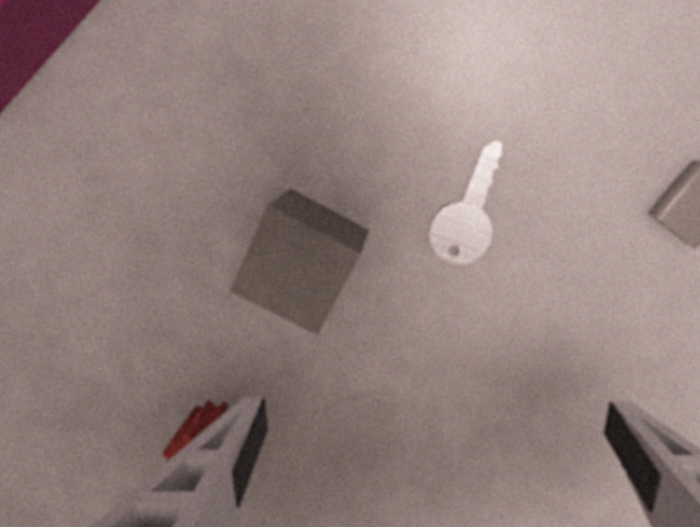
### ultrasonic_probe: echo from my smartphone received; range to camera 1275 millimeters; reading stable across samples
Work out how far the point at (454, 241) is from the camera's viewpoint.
174 millimeters or so.

